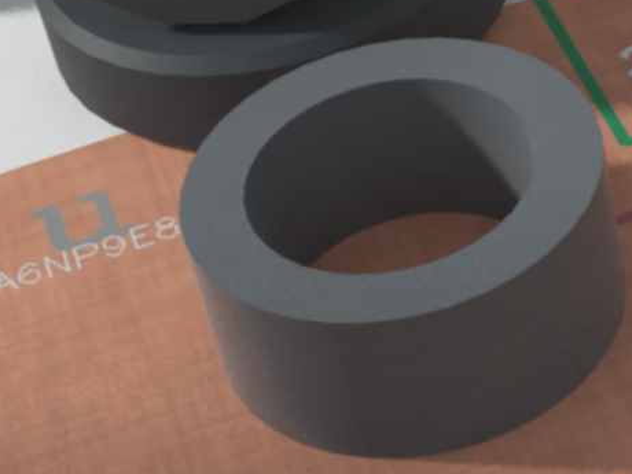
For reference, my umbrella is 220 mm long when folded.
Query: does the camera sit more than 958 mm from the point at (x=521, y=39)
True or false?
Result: False
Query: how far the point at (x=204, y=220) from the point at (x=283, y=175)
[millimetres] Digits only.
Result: 38
